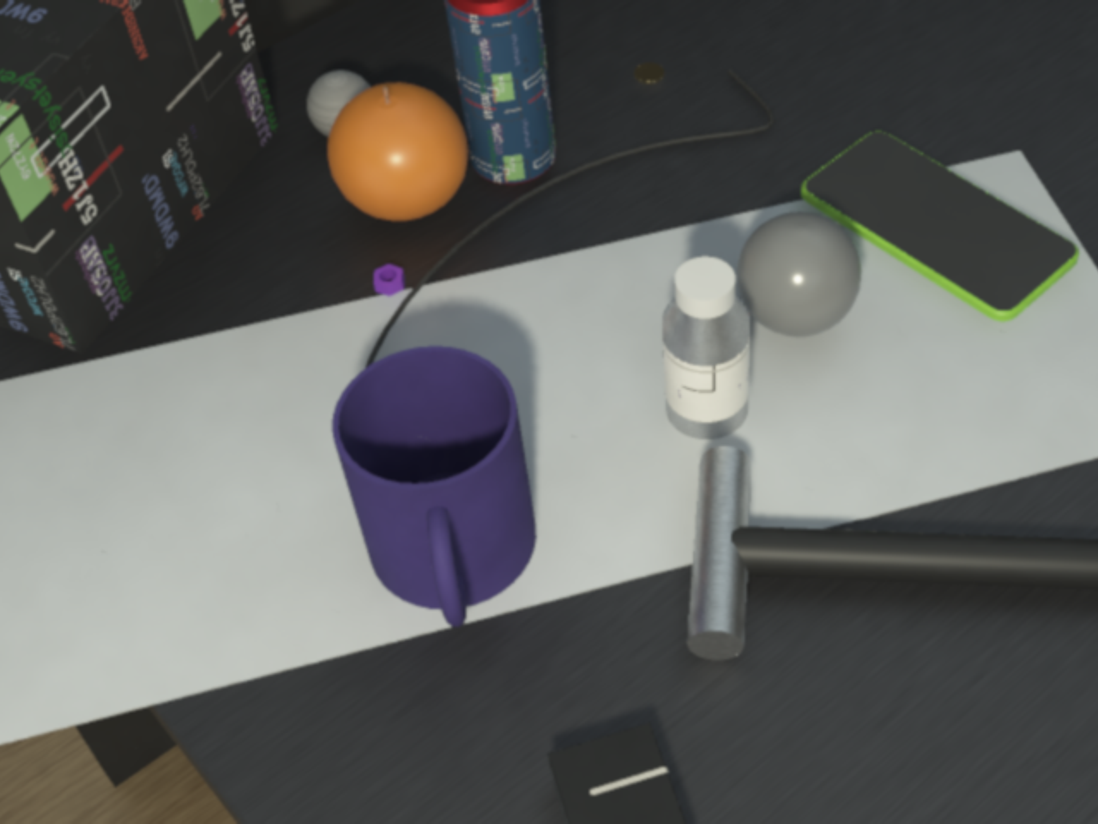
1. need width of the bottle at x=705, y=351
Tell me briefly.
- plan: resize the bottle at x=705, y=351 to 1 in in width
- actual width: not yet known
Around 1.7 in, I'd say.
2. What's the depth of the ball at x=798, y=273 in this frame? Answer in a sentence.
The depth is 34 in.
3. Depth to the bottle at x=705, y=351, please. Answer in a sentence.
It's roughly 32.1 in from the lens.
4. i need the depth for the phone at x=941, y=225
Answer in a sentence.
I'd estimate 37.6 in.
